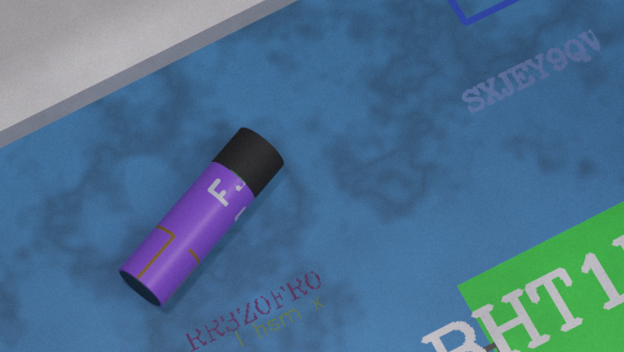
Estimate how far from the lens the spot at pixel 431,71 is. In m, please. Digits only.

0.764

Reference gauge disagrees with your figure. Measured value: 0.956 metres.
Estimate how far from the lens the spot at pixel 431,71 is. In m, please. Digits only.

0.956

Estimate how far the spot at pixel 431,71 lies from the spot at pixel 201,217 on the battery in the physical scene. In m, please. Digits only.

0.137

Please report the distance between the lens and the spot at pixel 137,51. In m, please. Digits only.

0.944

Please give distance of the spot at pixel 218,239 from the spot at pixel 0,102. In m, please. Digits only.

0.122

